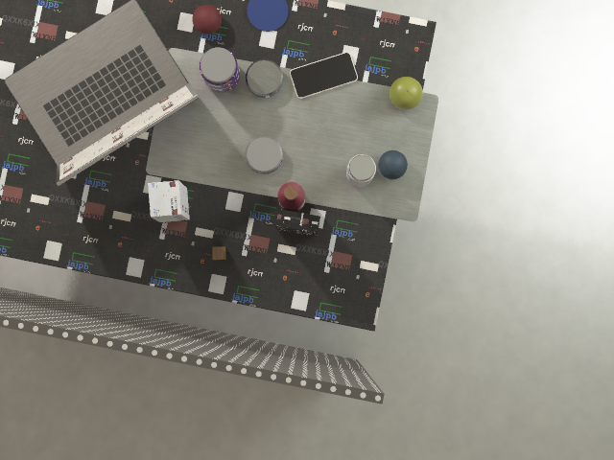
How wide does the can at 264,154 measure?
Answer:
around 8 cm
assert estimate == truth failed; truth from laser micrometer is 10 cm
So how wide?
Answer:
10 cm
